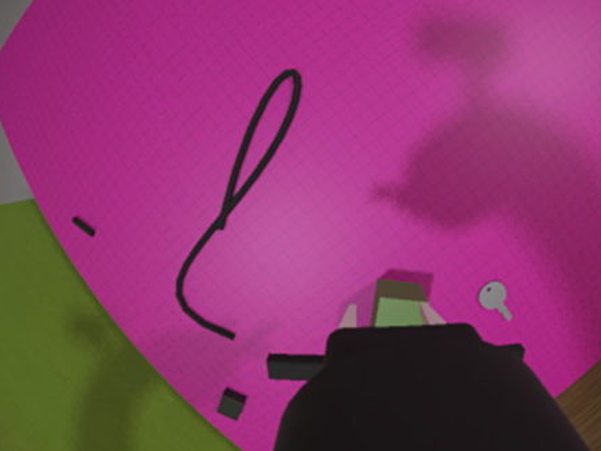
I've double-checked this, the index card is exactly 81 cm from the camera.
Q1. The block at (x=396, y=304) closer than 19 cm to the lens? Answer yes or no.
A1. no

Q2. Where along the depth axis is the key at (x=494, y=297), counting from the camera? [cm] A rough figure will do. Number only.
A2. 26

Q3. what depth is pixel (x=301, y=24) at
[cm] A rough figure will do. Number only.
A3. 25

